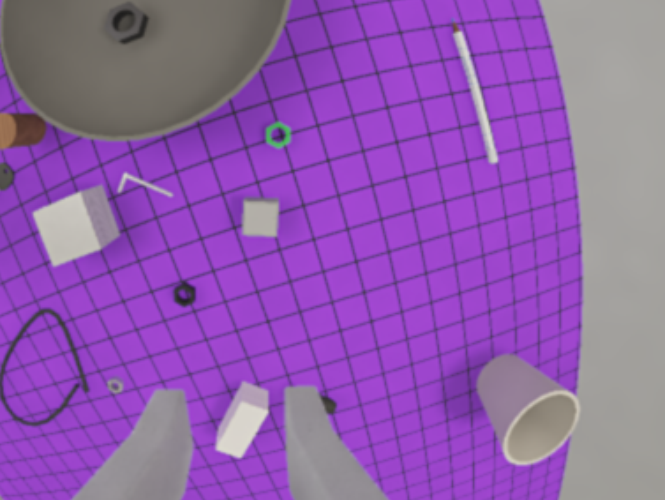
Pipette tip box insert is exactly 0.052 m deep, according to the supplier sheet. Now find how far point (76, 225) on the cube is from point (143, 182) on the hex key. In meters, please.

0.06 m.

